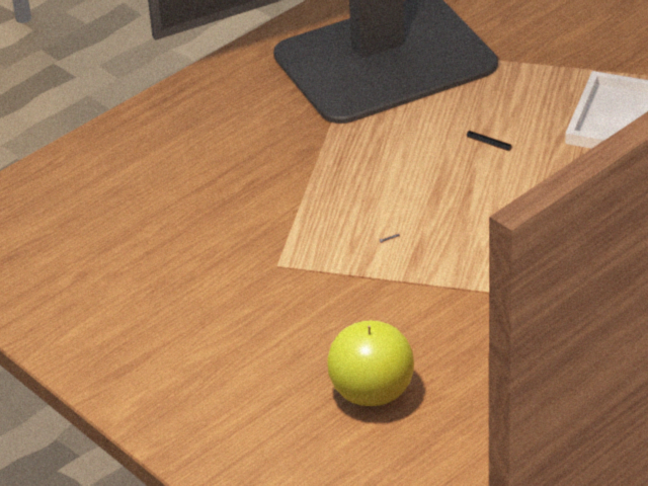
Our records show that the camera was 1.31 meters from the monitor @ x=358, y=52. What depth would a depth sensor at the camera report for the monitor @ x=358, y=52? 1.31 meters
